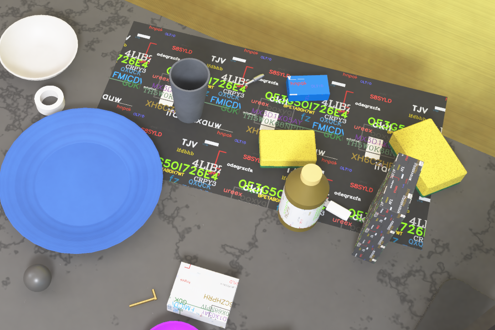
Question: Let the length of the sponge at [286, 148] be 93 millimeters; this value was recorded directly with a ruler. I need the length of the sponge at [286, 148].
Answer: 93 millimeters

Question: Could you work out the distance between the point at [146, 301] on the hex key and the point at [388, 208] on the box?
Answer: 384 millimeters

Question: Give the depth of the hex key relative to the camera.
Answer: 1118 millimeters

